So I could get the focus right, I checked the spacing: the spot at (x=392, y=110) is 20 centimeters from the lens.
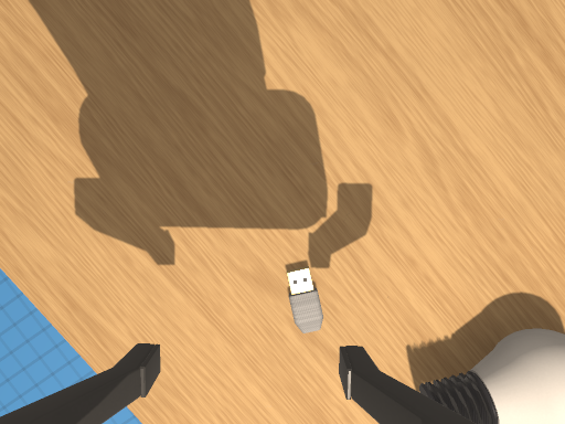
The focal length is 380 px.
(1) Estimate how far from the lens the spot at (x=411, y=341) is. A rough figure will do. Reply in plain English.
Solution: The distance from the camera to the spot at (x=411, y=341) is 21 centimeters.
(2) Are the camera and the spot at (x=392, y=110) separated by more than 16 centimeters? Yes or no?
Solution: Yes
